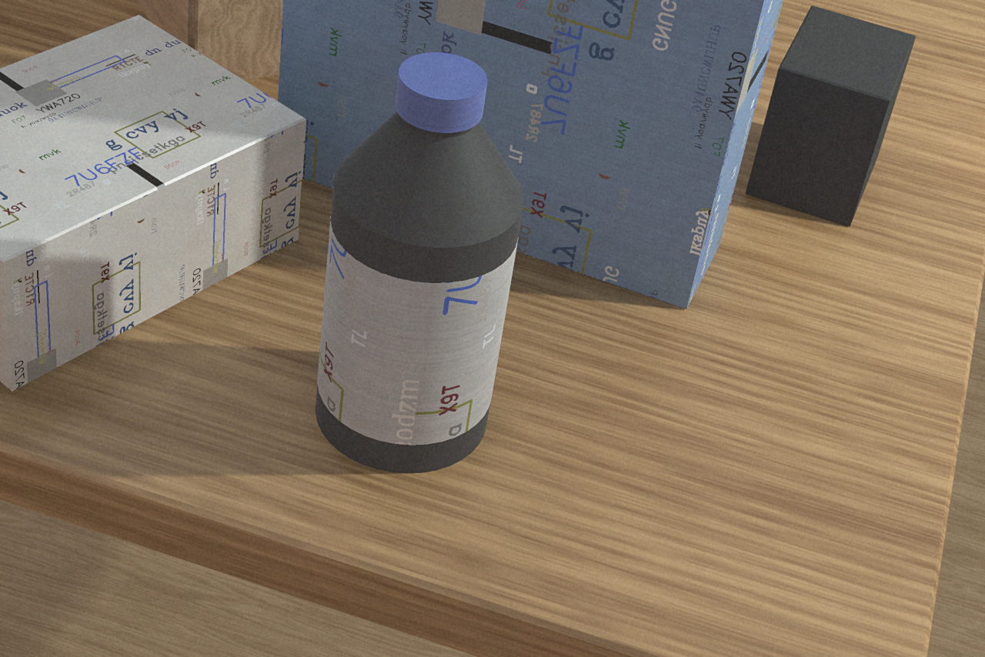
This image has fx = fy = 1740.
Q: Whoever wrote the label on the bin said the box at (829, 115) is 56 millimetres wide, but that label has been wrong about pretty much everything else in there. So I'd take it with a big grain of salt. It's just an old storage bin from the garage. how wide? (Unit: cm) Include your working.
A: Distance ≈ 78.9 cm
Opposite edges: (771, 96), (885, 132)
Size in pixels = √((885 − 771)² + (132 − 96)²) = 120 px
Physical size = distance × size in pixels ÷ focal length = 78.9 × 120 ÷ 1740 = 5.4 cm
